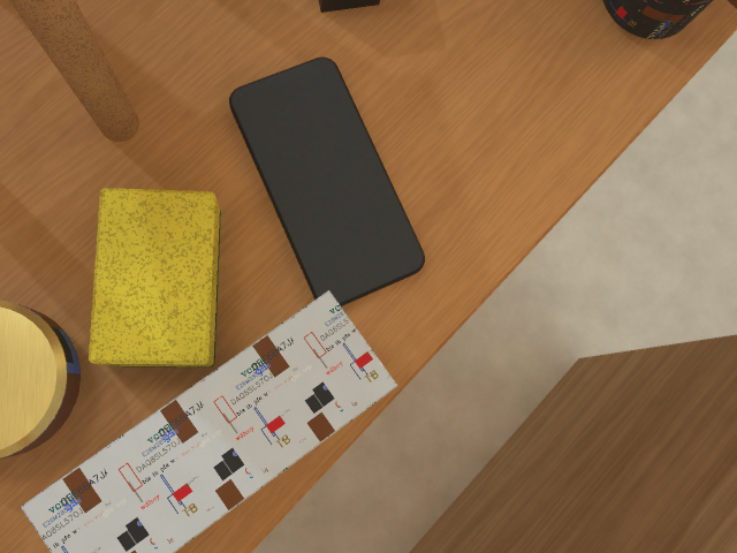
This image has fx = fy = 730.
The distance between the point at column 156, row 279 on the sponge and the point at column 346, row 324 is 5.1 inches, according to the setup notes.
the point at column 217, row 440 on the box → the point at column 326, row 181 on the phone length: 7.8 inches.
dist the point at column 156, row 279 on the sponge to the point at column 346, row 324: 5.1 inches.
